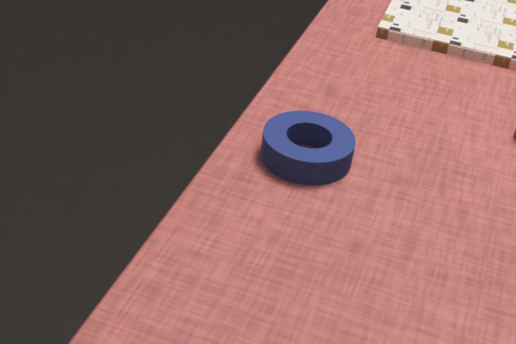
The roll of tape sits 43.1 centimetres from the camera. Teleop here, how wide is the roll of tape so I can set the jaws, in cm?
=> 5.3
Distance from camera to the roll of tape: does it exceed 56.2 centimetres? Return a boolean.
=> False
